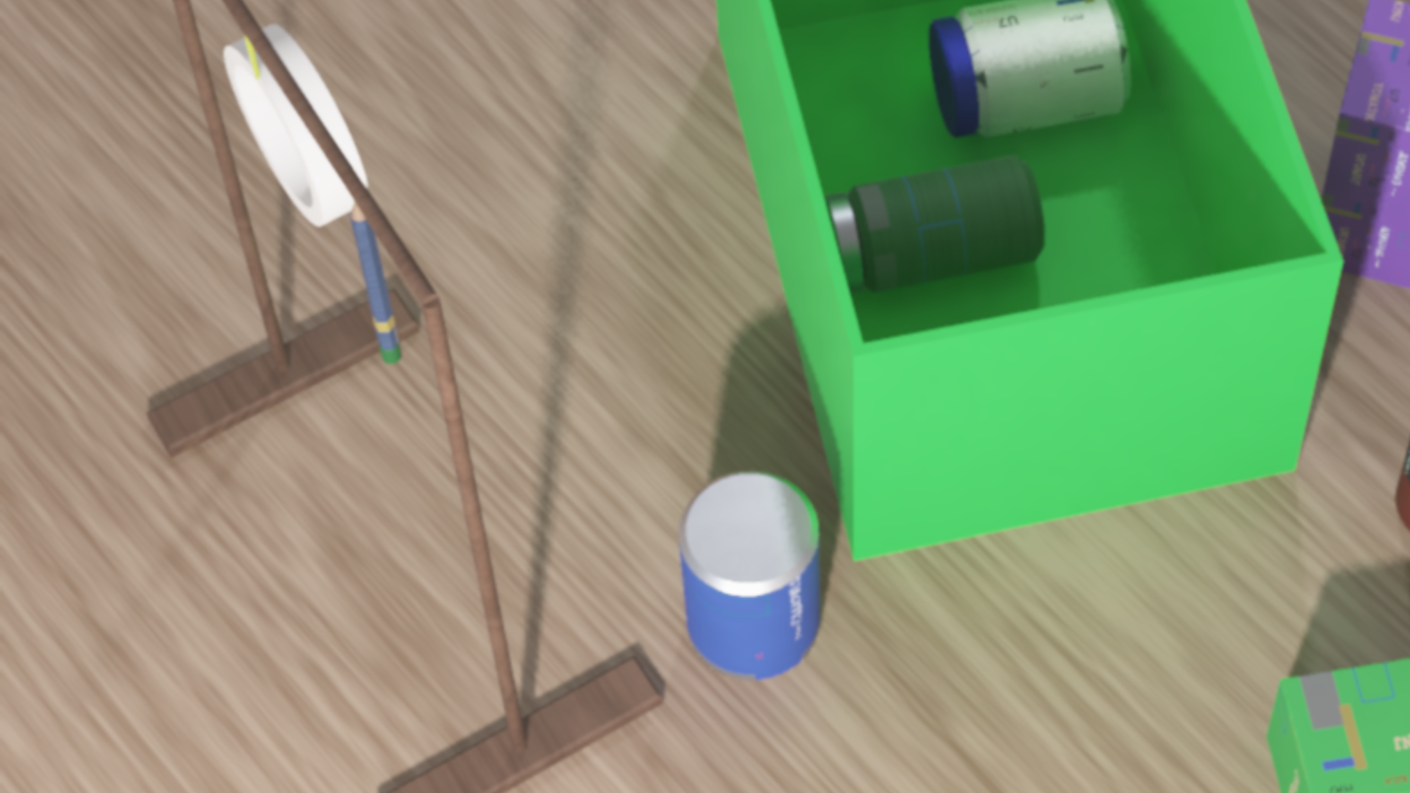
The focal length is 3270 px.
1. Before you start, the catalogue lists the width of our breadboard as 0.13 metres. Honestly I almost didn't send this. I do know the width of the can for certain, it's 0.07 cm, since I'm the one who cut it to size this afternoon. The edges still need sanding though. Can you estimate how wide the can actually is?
0.07 cm can't be right. It looks like about 0.07 metres.
